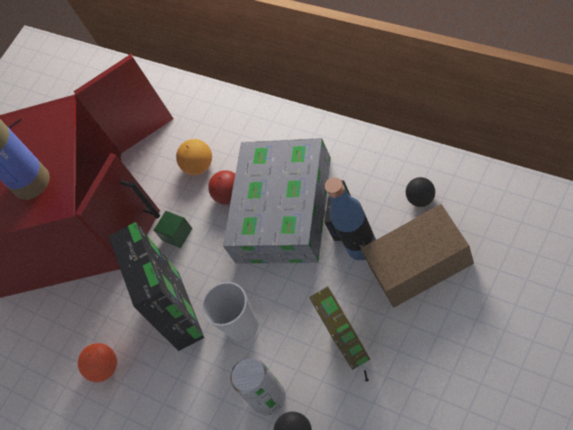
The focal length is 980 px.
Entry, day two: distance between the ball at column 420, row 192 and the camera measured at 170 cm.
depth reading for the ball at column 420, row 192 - 170 cm
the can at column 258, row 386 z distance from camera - 154 cm
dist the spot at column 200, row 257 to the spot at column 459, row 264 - 49 cm
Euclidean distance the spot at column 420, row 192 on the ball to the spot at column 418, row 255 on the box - 13 cm
